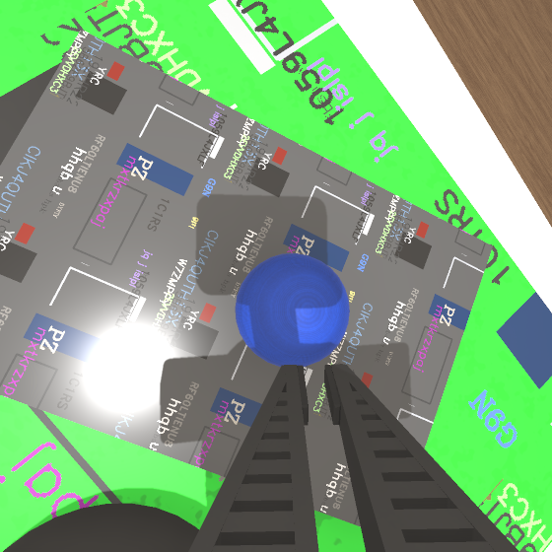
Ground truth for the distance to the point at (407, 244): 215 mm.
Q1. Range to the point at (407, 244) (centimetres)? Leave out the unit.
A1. 21.5

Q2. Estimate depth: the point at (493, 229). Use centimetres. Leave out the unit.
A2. 24.8

